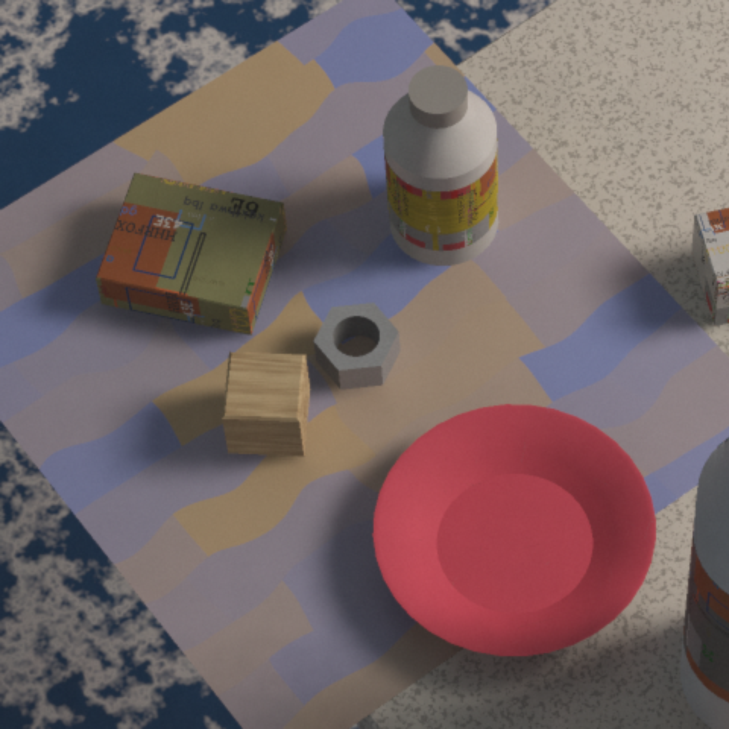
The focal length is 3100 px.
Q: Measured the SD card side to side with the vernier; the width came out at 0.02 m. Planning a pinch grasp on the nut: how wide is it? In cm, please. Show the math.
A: Distance from the camera ≈ 160.3 cm
Endpoints: (315, 350), (398, 341)
Size in pixels = √((398 − 315)² + (350 − 341)²) = 83 px
Actual size = distance from the camera × size in pixels ÷ focal length = 160.3 × 83 ÷ 3100 = 4.3 cm
